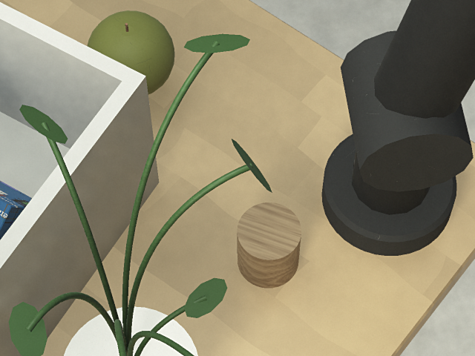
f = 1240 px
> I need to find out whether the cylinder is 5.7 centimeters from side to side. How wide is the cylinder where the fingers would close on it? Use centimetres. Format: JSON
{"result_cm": 5}
